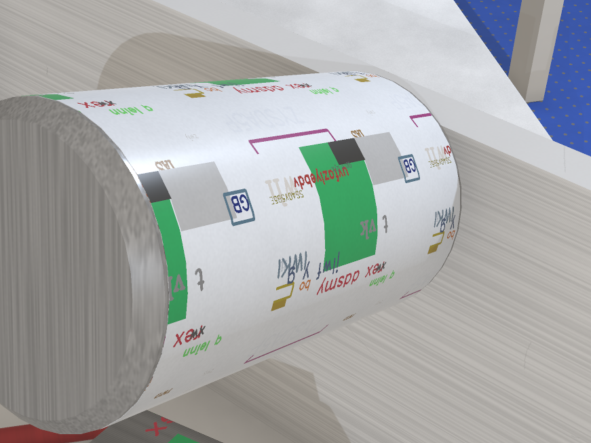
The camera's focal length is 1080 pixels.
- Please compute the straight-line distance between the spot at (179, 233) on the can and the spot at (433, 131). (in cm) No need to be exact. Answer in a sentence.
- I'd say 10 centimeters.
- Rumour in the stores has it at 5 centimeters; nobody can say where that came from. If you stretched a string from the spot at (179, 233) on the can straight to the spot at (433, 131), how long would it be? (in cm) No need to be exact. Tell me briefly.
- Approximately 10 centimeters.
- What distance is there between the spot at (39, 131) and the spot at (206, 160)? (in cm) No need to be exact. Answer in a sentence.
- It comes to 3 centimeters.
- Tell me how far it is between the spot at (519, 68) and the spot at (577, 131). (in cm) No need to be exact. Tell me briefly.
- 17 centimeters
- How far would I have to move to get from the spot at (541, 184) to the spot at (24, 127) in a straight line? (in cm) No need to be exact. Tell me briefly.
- Around 14 centimeters.
